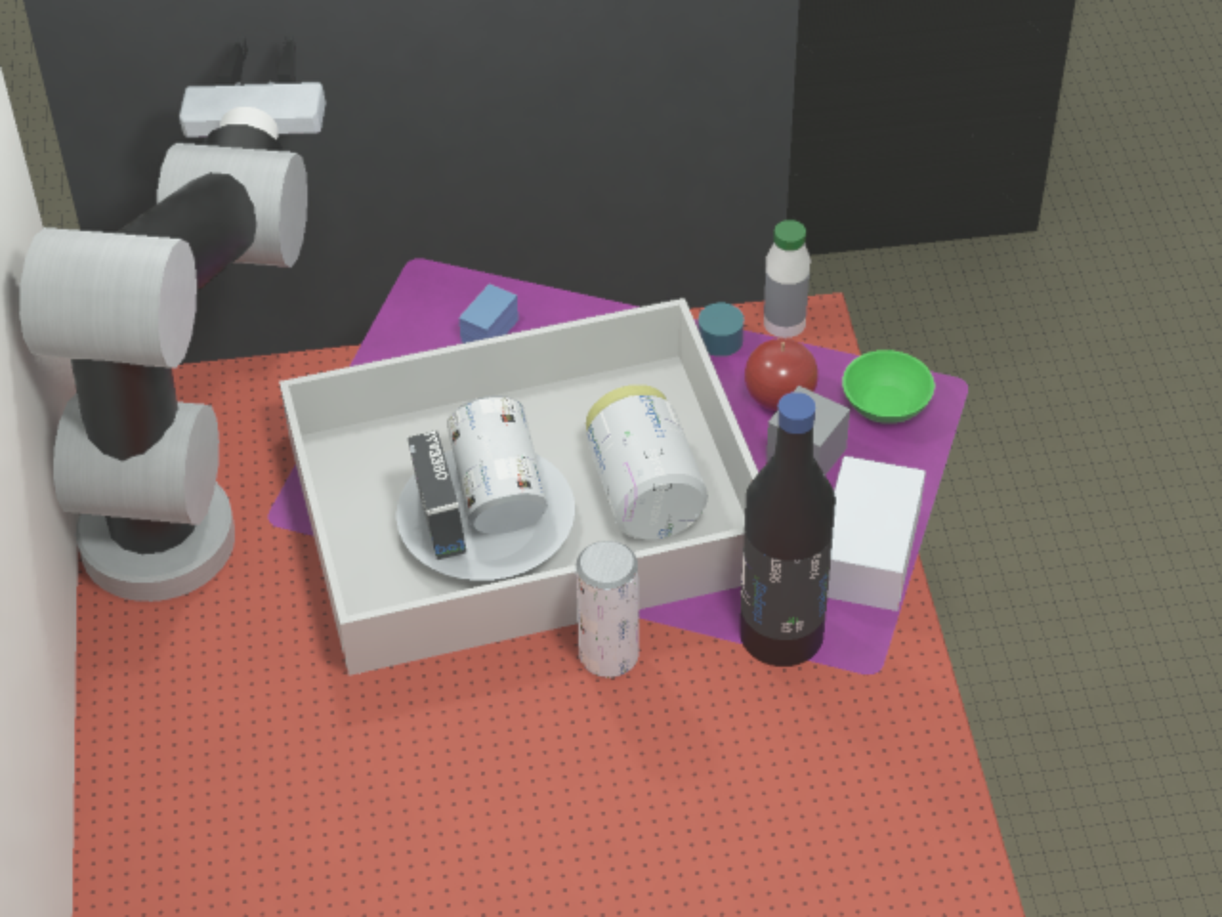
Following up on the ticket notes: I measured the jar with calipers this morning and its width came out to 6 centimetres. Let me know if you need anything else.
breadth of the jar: 6 centimetres
